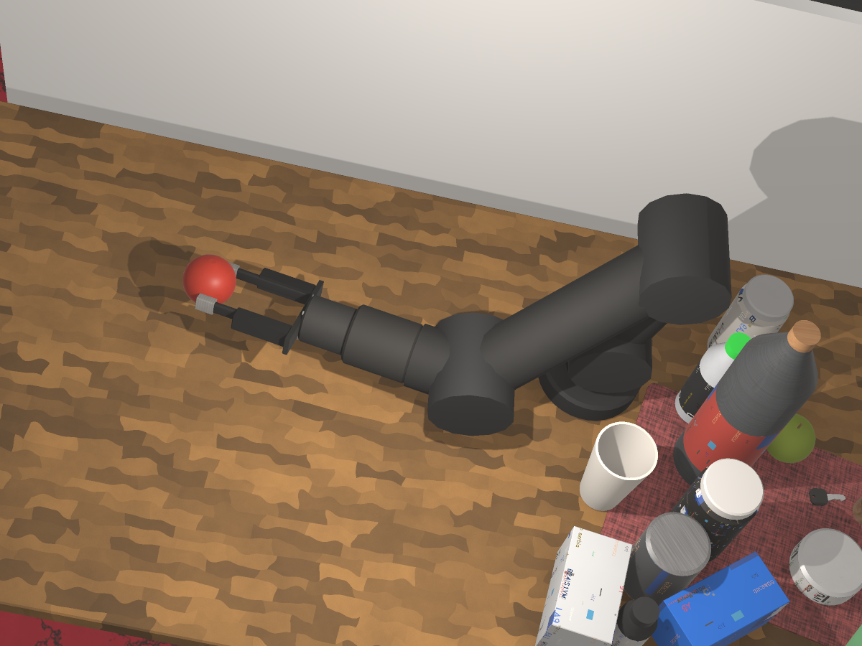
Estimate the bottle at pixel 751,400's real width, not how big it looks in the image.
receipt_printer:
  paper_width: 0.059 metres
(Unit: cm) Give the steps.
Distance from the camera ≈ 160.2 cm
Opposite edges: (721, 378), (782, 429)
Size in pixels = √((782 − 721)² + (429 − 378)²) = 80 px
Focal length ≈ 1460 px
True size = distance from the camera × size in pixels / focal length = 160.2 × 80 / 1460 = 8.8 cm
